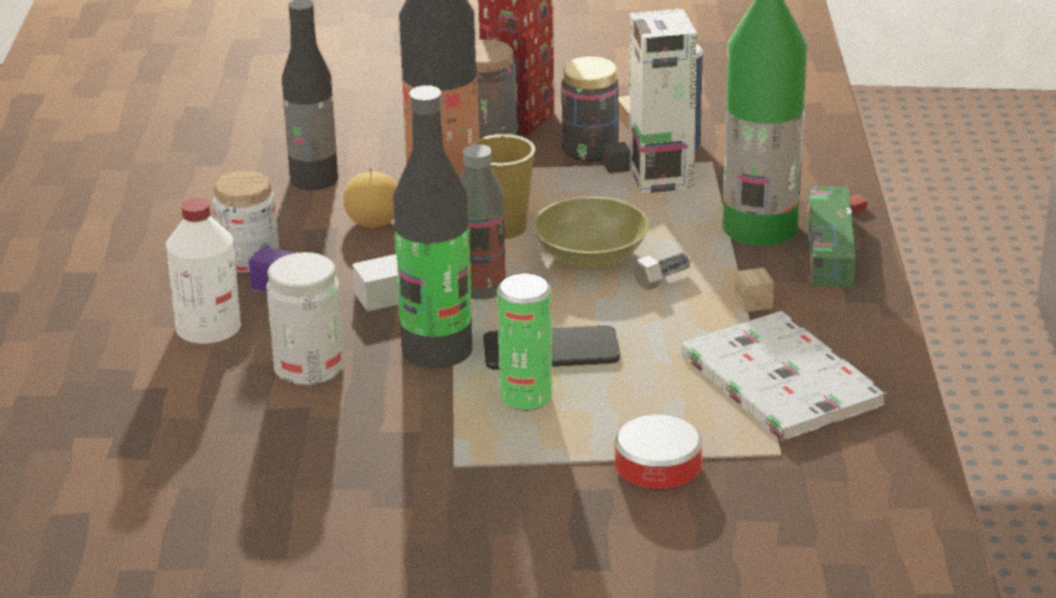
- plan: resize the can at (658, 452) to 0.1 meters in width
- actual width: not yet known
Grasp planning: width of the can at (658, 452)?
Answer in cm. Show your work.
Depth ≈ 209.6 cm
Edges: (614, 452), (701, 452)
Apparent span = 701 − 614 = 87 px
Focal length ≈ 2180 px
Real span = depth × apparent span / focal length = 209.6 × 87 / 2180 = 8.4 cm
